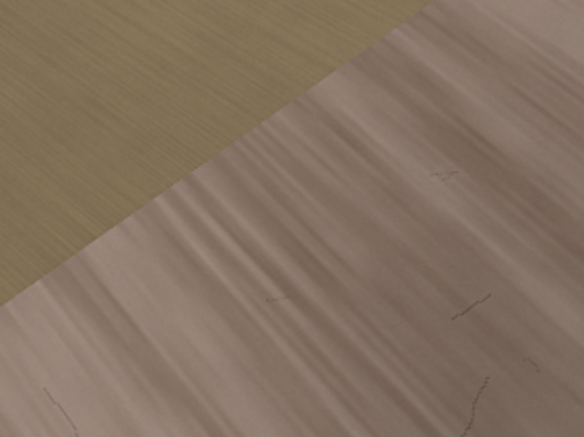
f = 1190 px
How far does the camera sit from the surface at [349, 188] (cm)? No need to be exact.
32 cm.
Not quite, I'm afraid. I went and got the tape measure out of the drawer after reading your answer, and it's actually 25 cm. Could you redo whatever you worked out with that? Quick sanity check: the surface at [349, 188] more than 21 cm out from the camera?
Yes.
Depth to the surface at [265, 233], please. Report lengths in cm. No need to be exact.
25 cm.
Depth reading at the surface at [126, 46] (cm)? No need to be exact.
30 cm.
